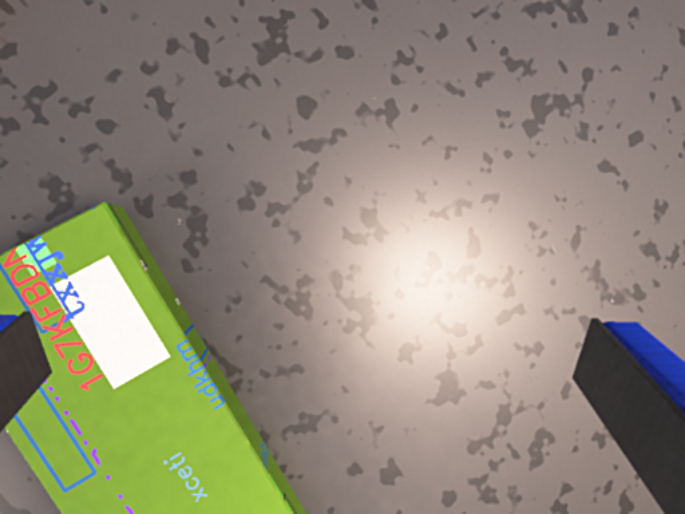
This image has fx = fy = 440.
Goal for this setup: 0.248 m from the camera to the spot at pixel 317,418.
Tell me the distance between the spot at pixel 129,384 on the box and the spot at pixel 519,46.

About 0.215 m.

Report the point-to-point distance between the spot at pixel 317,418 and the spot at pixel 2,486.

About 0.122 m.

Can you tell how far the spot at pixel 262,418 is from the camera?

About 0.183 m.

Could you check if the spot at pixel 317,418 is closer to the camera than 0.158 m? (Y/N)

N.

